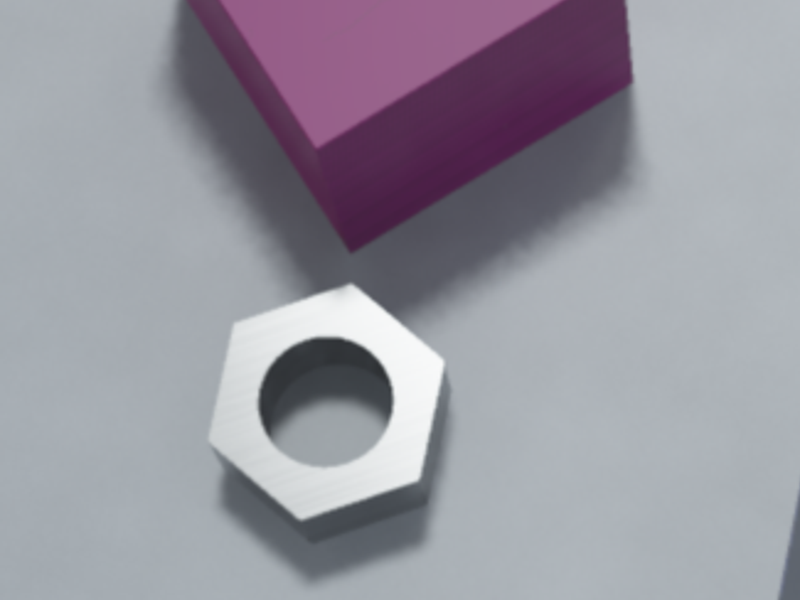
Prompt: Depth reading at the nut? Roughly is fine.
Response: approx. 75cm

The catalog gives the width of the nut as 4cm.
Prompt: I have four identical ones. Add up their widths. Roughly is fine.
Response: 16cm

